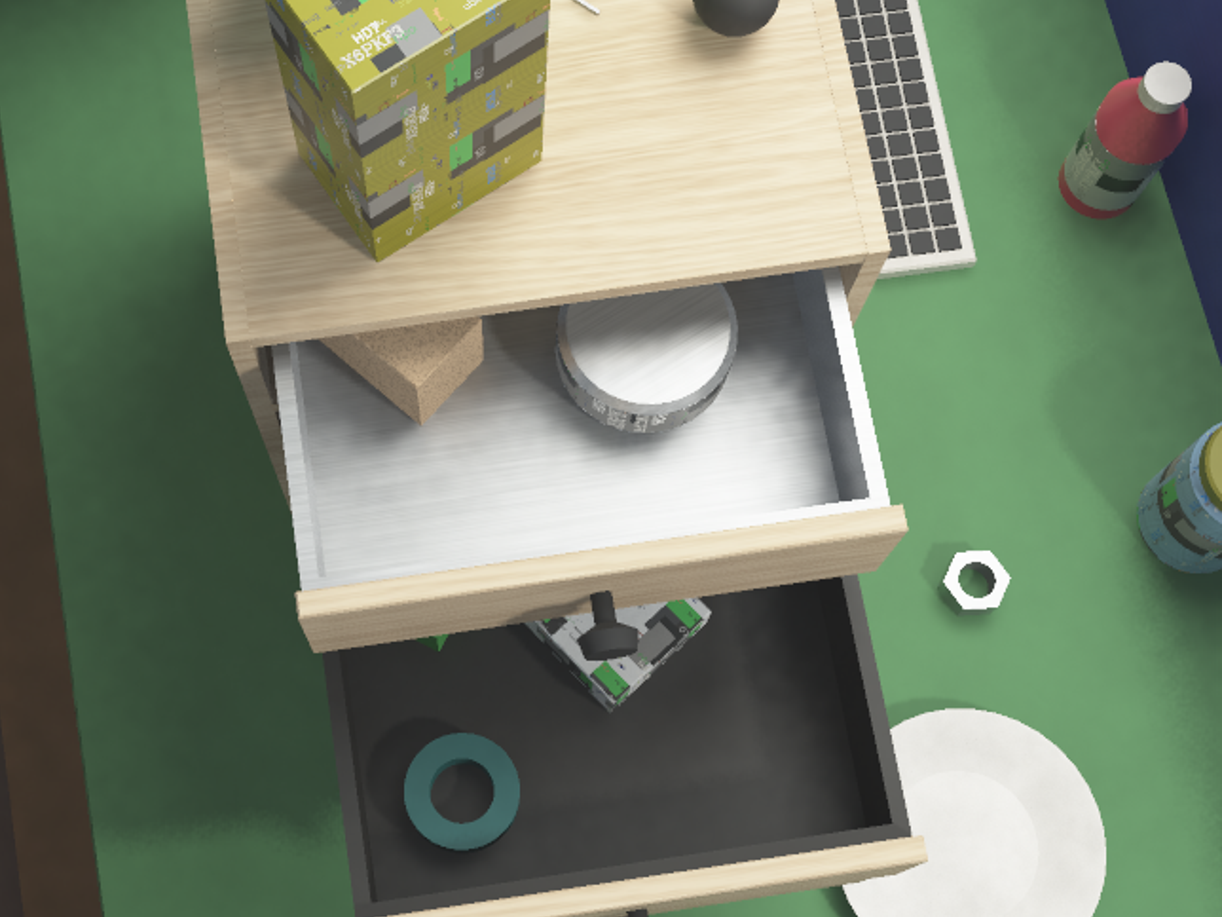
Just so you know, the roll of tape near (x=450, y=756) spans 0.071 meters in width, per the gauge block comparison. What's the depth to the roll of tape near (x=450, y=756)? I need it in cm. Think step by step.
True span ≈ 7.1 cm (given)
Endpoints: (405, 793), (518, 793)
Apparent span = 518 - 405 = 113 px
Focal length ≈ 1880 px
Distance = focal length · true span / apparent span = 1880 · 7.1 / 113 = 118.1 cm
